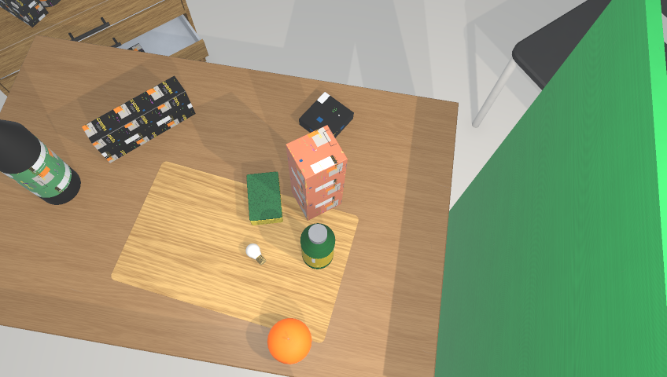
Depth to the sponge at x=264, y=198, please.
Depth: 93.1 centimeters.
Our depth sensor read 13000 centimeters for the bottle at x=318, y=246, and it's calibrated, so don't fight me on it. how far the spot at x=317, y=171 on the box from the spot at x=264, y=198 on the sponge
It's about 20.2 centimeters.
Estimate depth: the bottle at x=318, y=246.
It looks closer to 81.6 centimeters, so I'd double-check that 13000 centimeters.
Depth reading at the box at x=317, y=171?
76.2 centimeters from the camera.
